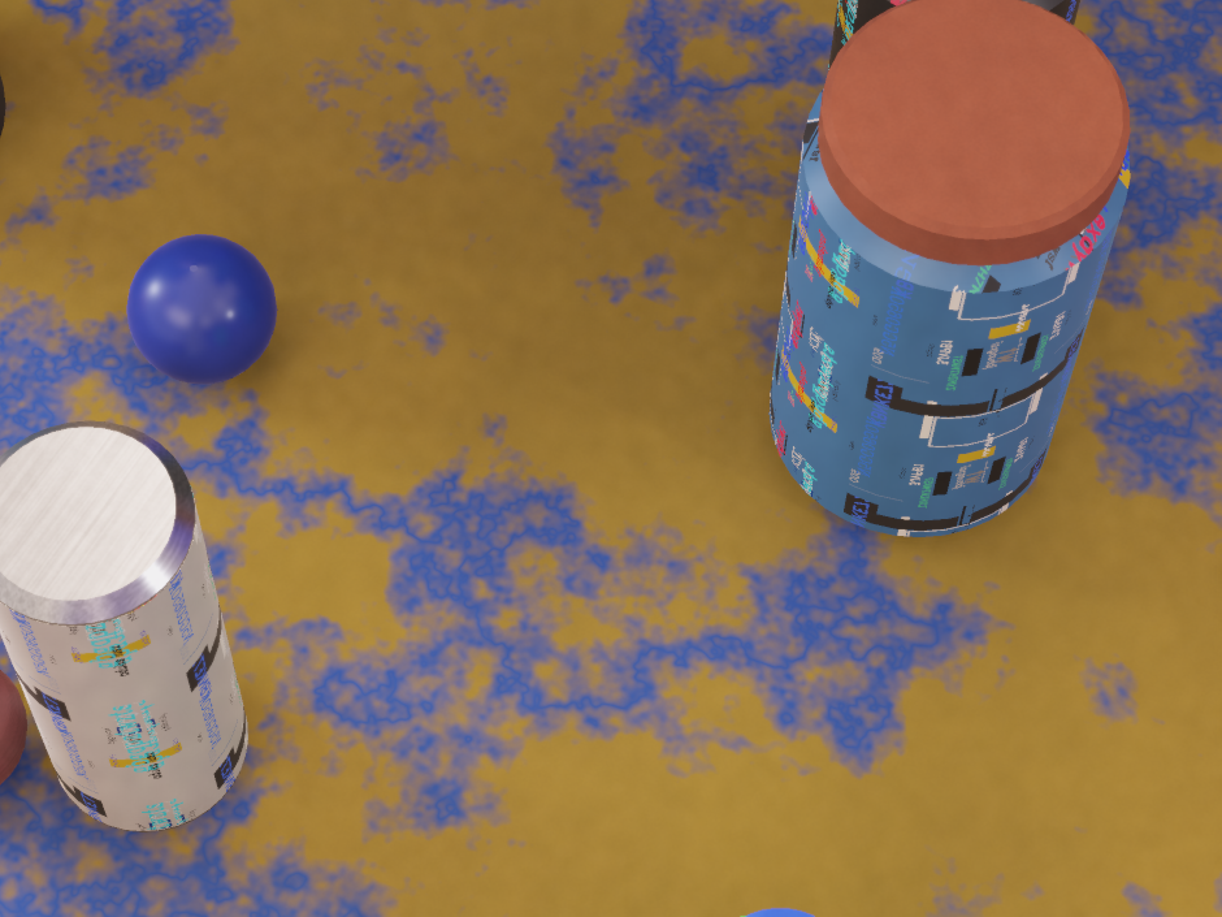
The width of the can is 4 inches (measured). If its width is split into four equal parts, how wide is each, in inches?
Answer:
1 inch.
